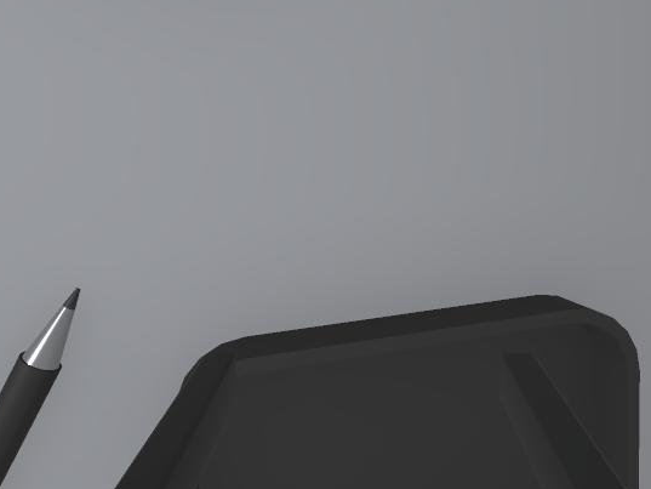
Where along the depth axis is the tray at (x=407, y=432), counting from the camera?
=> Around 0.185 m.
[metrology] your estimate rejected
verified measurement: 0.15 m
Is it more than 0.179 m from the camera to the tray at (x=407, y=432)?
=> Nope
